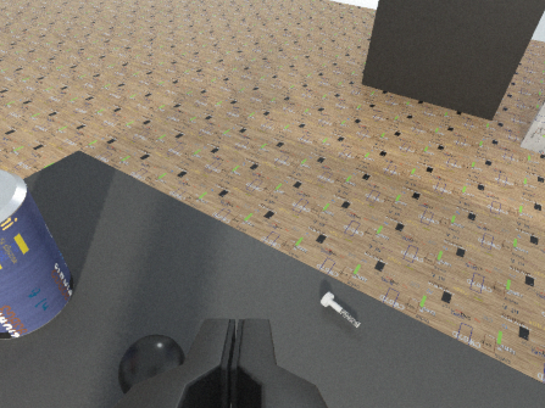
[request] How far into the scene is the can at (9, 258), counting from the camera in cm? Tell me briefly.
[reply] The camera is 24 cm from the can at (9, 258).
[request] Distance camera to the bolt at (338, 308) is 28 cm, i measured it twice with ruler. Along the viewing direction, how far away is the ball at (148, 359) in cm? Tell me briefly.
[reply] 21 cm.
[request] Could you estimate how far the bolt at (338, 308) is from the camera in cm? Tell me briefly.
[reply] That's given as 28 cm.
